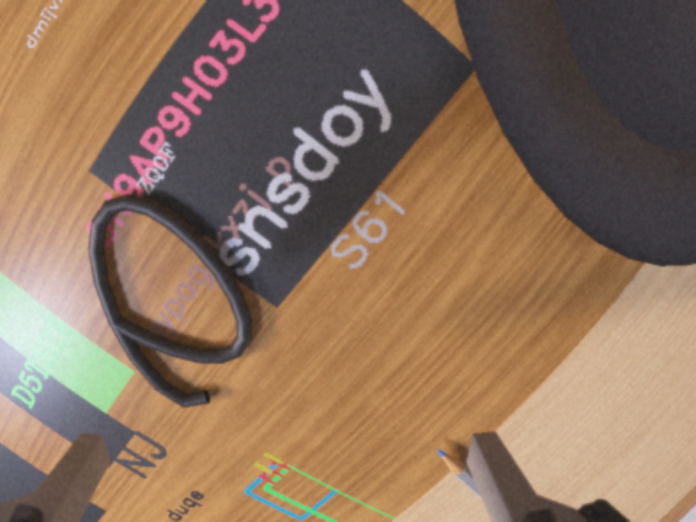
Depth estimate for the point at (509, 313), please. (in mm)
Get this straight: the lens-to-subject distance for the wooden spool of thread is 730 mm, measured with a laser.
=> about 192 mm
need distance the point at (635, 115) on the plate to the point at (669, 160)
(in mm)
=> about 27 mm
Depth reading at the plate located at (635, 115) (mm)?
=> about 165 mm
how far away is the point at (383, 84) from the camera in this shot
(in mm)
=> about 158 mm
